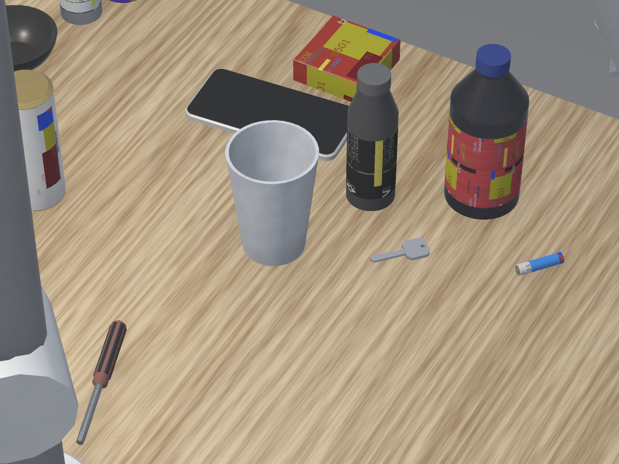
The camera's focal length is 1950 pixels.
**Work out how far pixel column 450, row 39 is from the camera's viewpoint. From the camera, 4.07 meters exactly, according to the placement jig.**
4.07 meters

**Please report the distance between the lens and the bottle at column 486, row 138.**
2.09 meters

